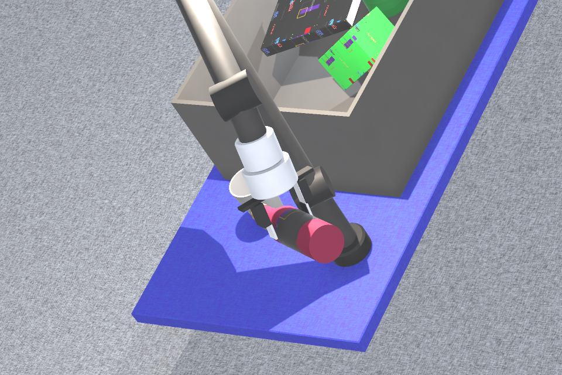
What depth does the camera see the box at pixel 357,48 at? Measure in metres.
Somewhere near 4.01 m.
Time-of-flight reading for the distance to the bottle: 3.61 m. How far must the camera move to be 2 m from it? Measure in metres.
Going by the figure you gave, it's 1.61 m.
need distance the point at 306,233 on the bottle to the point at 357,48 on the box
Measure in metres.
It comes to 0.76 m.
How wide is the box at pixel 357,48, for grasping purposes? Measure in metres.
0.08 m wide.
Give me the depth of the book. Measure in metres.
That's 4.4 m.
